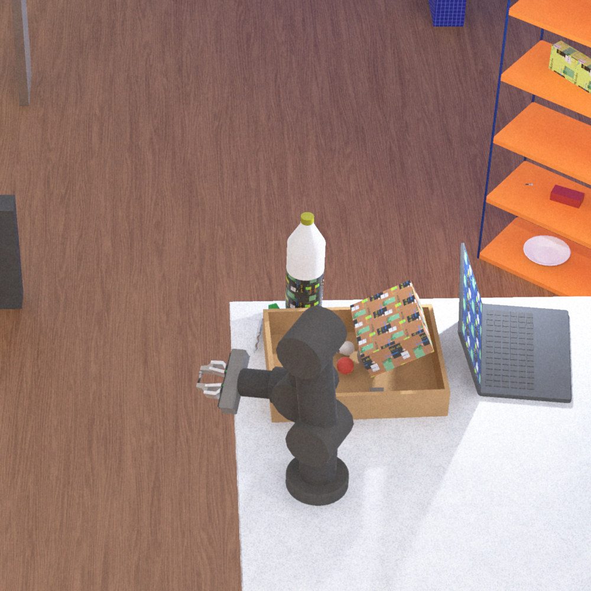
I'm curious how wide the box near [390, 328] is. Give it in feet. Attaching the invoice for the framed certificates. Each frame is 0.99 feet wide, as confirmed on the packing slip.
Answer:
0.5
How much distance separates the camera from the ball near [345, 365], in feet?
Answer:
14.4
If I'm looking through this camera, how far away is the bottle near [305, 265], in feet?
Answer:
14.5
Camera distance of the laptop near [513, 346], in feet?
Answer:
14.8
